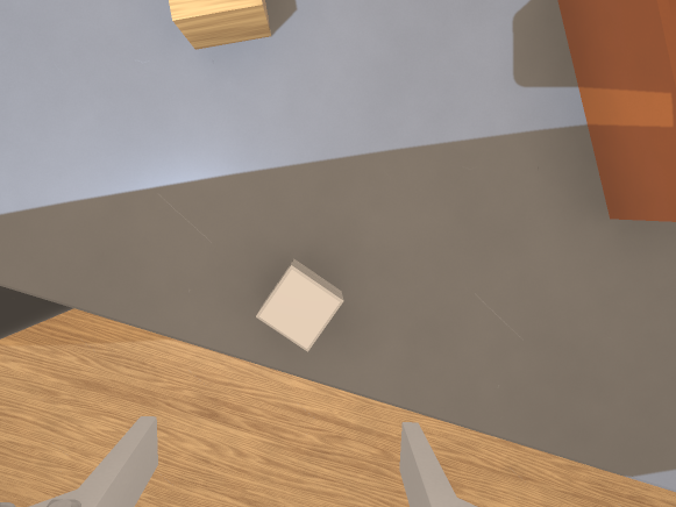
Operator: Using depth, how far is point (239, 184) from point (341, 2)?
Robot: around 4.2 inches
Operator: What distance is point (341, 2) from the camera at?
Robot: around 9.9 inches
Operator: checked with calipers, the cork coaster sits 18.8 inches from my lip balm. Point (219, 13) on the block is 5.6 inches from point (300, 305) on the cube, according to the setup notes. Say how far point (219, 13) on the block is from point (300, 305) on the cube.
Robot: 5.6 inches
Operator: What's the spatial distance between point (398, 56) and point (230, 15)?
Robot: around 3.6 inches
